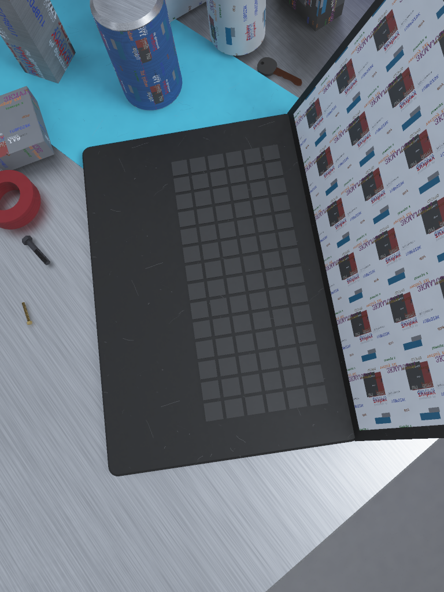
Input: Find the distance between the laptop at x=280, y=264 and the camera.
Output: 0.474 metres
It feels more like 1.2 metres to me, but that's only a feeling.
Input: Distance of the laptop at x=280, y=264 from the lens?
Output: 0.474 metres
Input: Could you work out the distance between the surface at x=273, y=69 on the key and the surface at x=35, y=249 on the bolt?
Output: 0.321 metres
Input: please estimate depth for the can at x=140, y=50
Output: 0.448 metres
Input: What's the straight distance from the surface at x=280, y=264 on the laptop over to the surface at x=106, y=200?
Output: 0.189 metres
